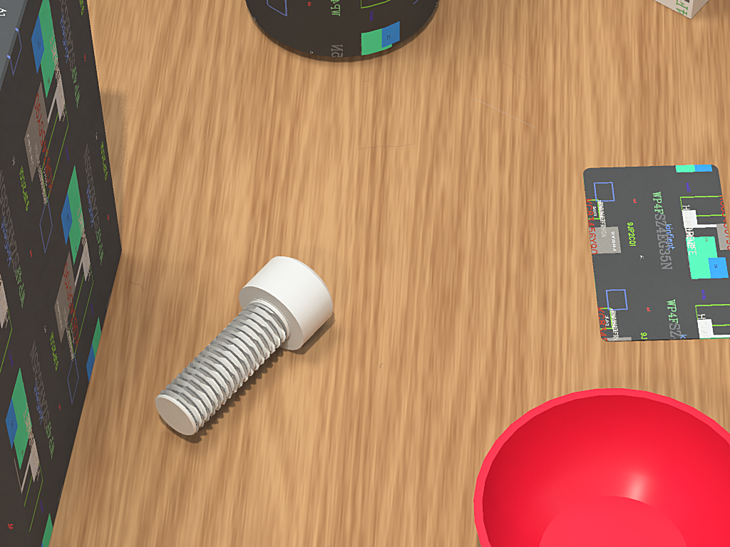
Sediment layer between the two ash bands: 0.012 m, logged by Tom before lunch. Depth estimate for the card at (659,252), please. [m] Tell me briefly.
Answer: Close to 0.964 m.
